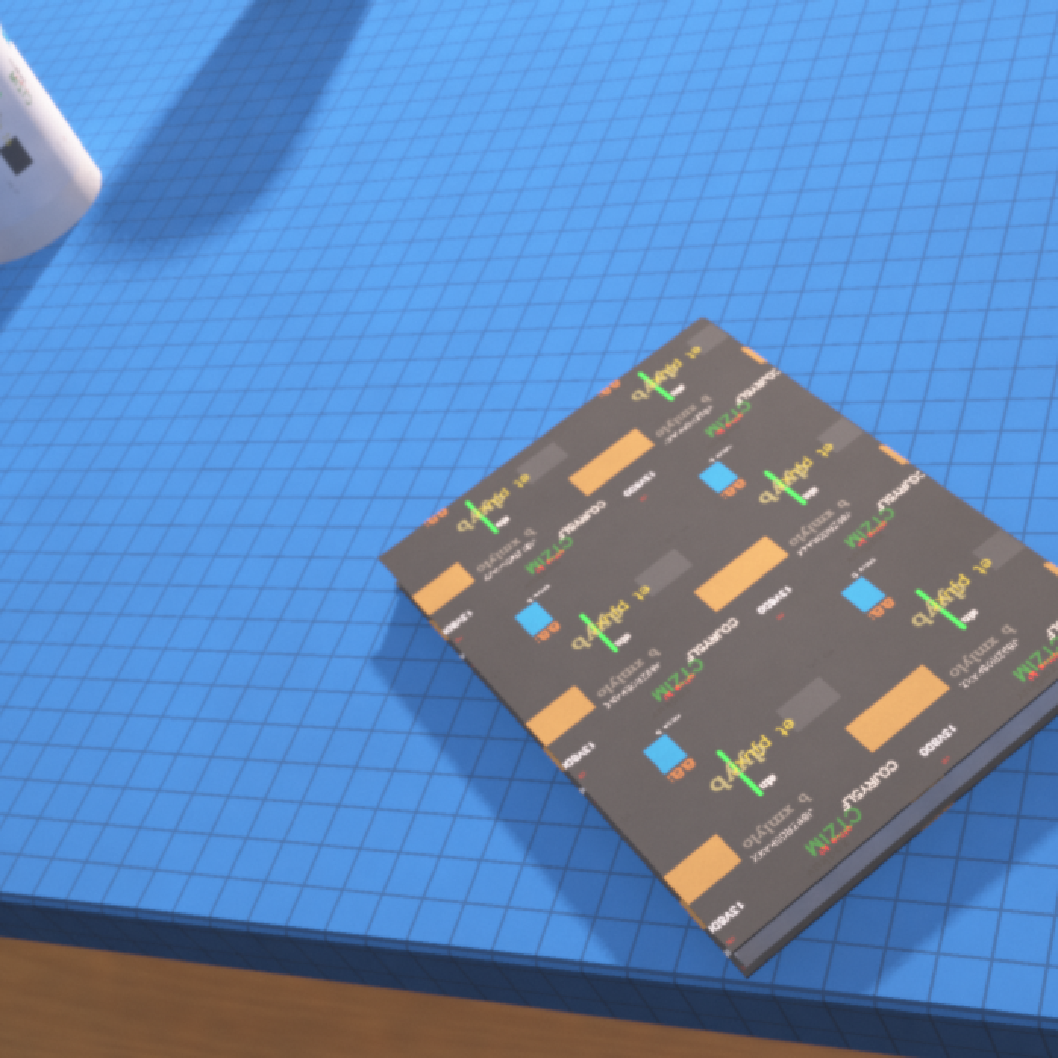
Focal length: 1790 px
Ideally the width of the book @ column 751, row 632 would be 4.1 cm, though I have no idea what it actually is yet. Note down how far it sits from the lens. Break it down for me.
Actual size ≈ 12.7 cm
Endpoints: (565, 773), (912, 465)
Apparent size = √((912 − 565)² + (773 − 465)²) = 464 px
Distance = focal length × actual size / apparent size = 1790 × 12.7 / 464 = 49.0 cm
